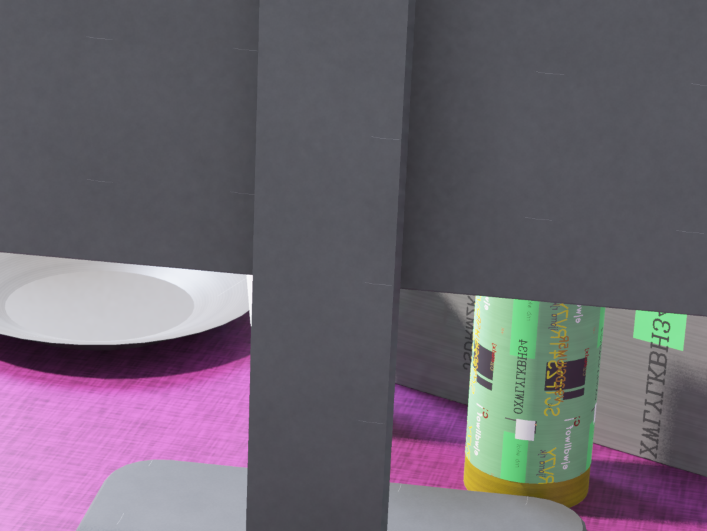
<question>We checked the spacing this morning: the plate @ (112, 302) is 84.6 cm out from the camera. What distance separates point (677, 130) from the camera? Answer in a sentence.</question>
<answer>The camera is 56.8 cm from point (677, 130).</answer>
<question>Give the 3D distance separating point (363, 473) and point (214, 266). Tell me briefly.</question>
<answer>7.6 cm</answer>
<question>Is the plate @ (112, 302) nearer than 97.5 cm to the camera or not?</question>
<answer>Yes.</answer>
